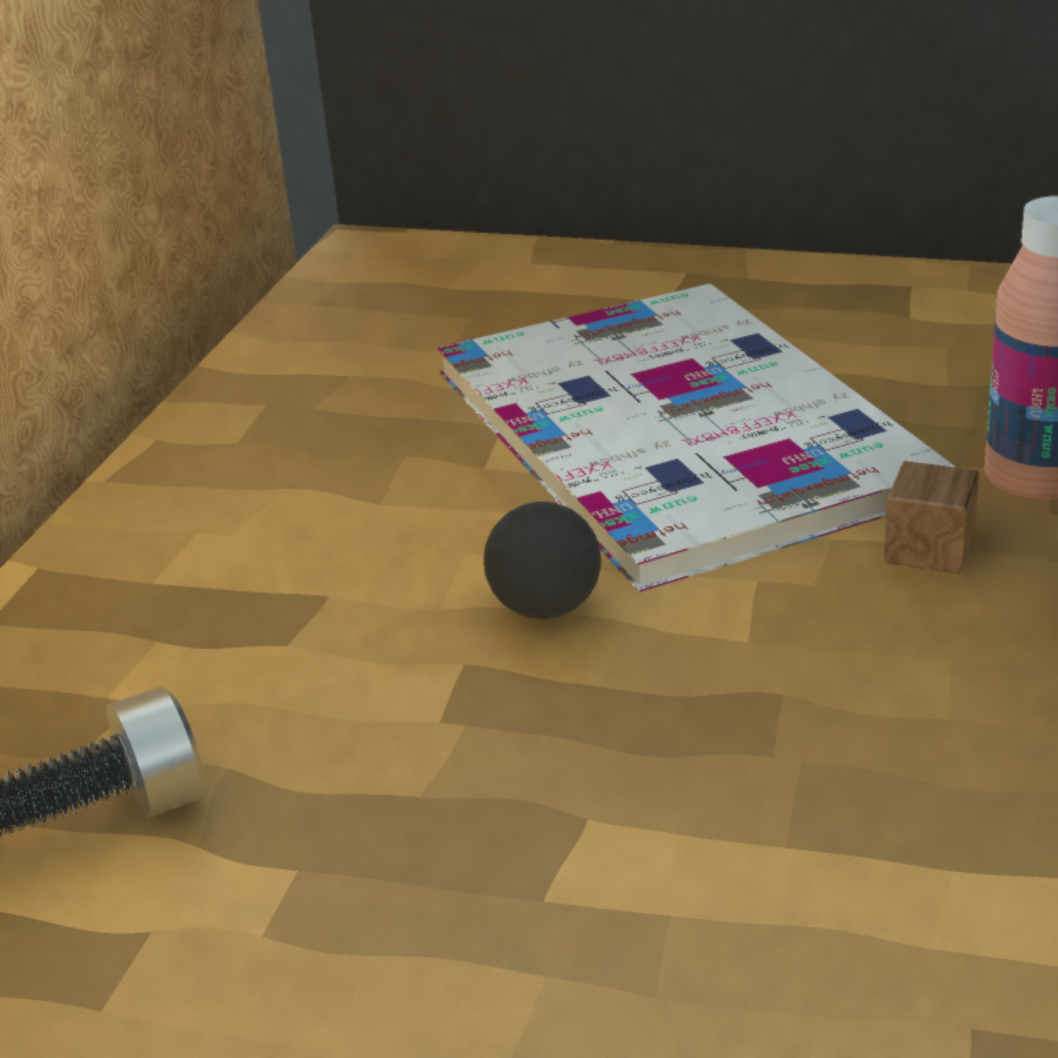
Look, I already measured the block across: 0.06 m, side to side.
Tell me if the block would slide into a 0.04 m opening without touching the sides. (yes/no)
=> no
